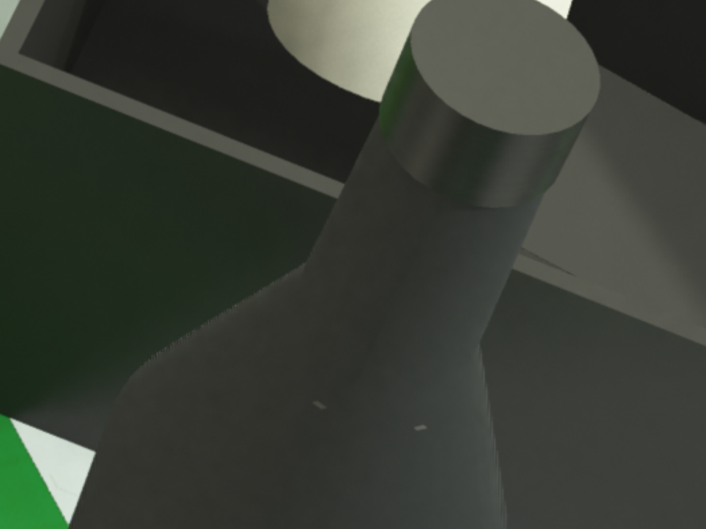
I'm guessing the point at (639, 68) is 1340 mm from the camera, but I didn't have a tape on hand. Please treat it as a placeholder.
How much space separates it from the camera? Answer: 895 mm
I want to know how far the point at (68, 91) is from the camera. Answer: 680 mm
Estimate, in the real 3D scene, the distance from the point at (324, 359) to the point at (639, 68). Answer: 413 mm
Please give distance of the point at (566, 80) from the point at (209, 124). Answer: 393 mm
